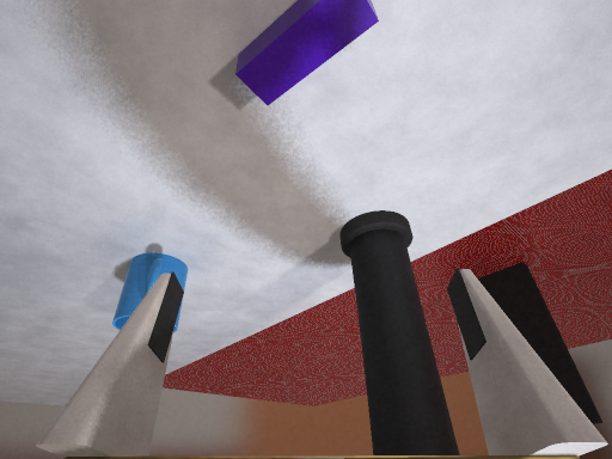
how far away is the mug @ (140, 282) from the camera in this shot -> around 43.9 cm
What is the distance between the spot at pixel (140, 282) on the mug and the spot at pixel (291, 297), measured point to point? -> around 24.7 cm
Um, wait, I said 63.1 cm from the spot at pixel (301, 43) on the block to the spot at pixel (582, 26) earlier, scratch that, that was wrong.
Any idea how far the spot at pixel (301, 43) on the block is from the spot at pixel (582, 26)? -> around 20.6 cm
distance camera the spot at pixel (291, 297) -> around 59.5 cm
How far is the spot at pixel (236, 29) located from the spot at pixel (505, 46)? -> around 19.9 cm
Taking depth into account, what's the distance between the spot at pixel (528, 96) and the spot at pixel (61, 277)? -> around 62 cm
